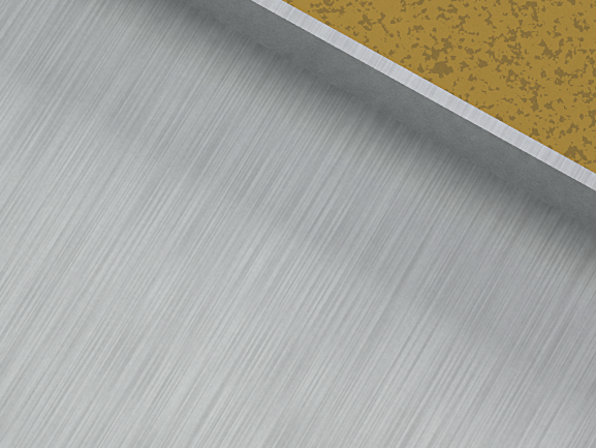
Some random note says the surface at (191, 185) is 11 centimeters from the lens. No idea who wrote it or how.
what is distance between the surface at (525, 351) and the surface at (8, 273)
9.6 centimeters
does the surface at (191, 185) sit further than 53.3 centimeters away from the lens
no
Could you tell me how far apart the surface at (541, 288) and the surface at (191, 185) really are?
6.8 centimeters
